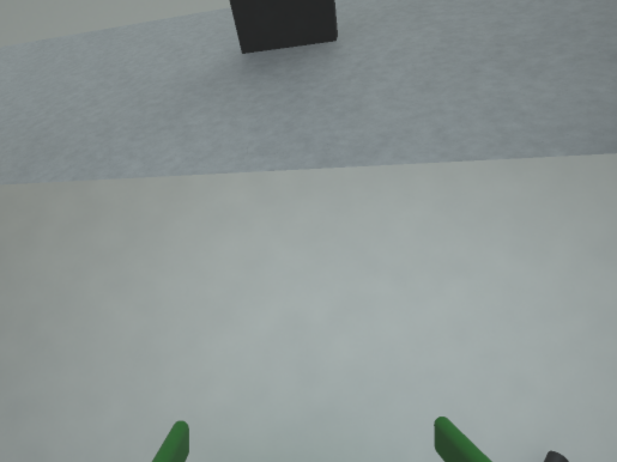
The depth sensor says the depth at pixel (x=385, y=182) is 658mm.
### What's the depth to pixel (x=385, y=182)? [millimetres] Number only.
658

